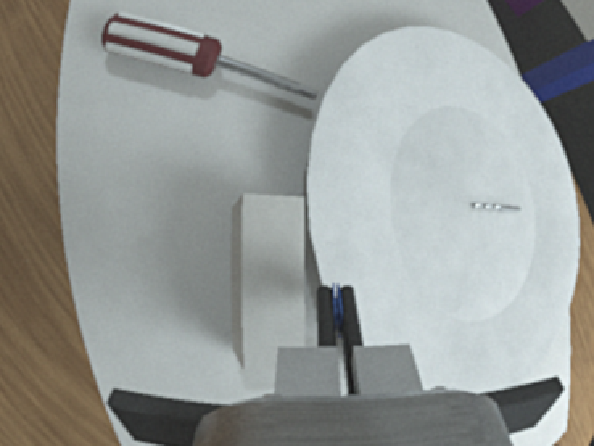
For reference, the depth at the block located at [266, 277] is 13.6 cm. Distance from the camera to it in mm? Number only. 136
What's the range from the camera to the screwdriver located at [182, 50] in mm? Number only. 149
